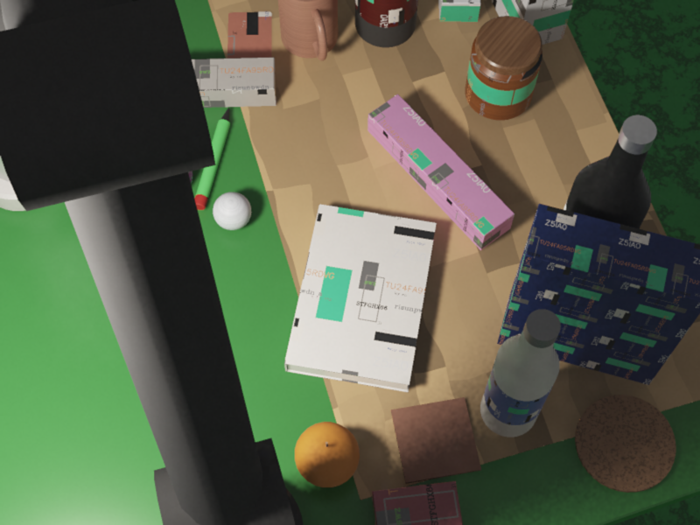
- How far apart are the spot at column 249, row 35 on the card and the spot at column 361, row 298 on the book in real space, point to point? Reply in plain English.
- Roughly 15.4 in in a straight line.
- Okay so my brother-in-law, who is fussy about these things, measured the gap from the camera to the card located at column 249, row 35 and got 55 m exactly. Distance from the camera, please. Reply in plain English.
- I think there's been a mix-up: it looks like 55.4 in, not 55 m.
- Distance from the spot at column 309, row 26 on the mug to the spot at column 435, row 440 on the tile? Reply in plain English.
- About 19.9 in, straight-line.
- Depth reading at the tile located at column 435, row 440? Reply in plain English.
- About 46.5 in from the camera.
